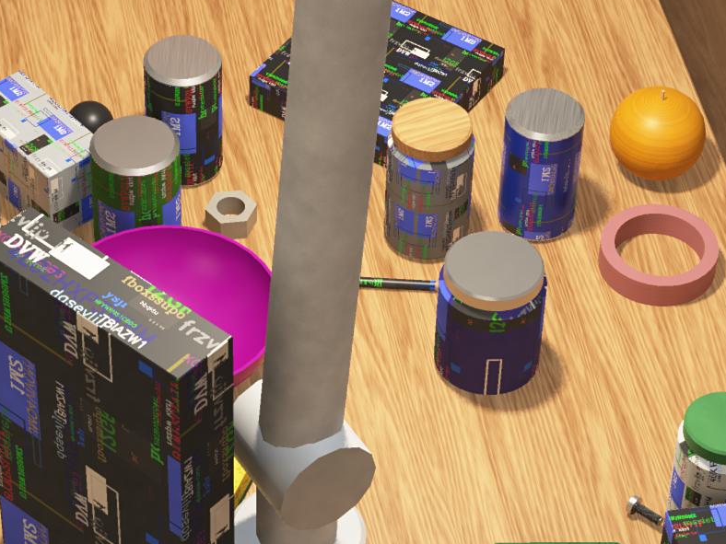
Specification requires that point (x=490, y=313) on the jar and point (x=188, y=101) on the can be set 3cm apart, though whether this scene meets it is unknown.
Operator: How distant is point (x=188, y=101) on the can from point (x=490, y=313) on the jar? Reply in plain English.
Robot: Around 34cm, point to point.
